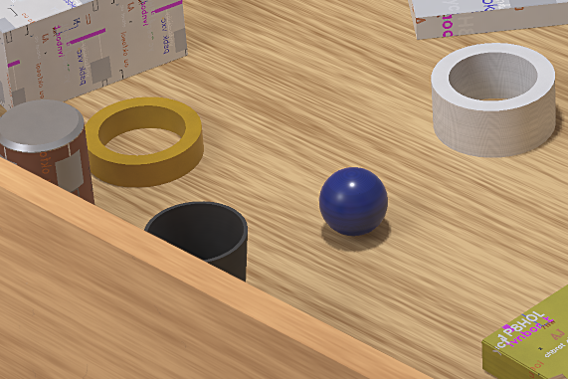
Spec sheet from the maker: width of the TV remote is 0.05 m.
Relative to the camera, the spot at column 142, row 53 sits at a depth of 2.58 m.
